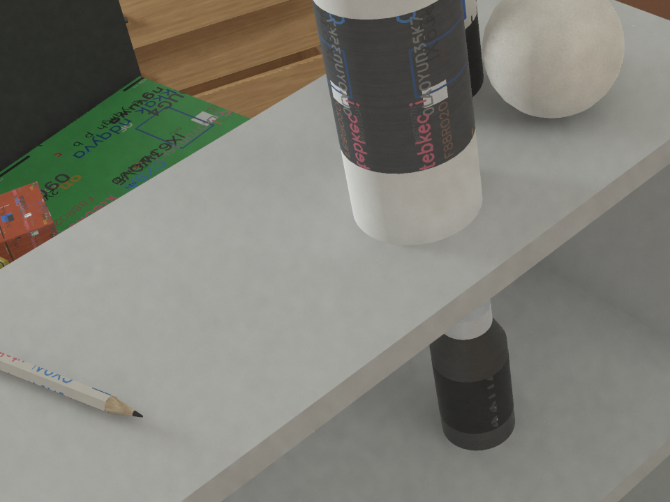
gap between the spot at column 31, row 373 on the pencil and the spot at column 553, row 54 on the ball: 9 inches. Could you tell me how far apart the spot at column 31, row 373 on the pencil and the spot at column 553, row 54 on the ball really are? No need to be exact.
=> 9 inches.
